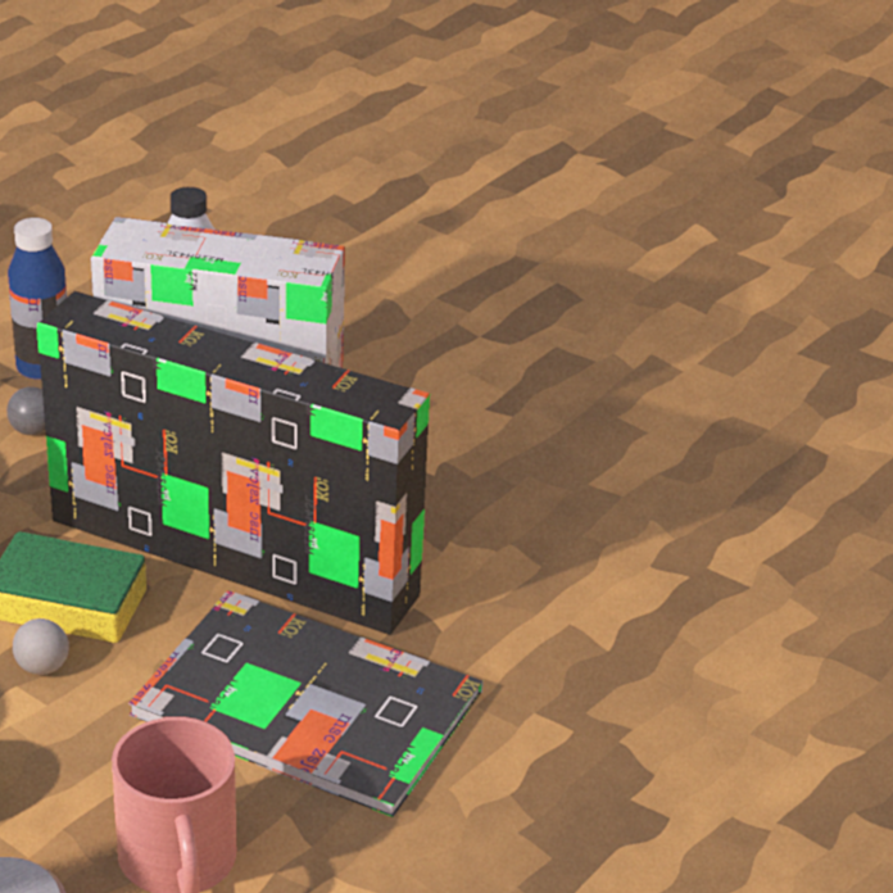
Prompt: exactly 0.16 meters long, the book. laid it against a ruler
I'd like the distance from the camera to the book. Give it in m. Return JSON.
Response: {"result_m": 1.22}

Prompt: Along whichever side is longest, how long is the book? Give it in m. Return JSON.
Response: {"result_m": 0.16}

